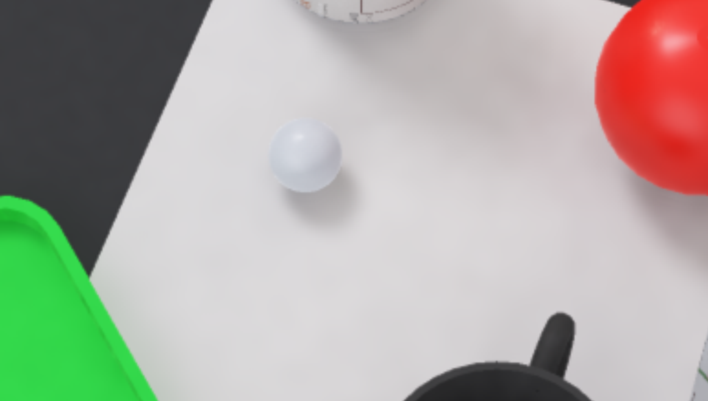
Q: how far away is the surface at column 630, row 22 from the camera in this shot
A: The camera is 101 cm from the surface at column 630, row 22.
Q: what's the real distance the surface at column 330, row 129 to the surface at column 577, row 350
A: Somewhere around 12.6 cm.
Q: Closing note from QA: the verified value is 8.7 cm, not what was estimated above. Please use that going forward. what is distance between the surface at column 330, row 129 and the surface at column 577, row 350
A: I get 8.7 cm.
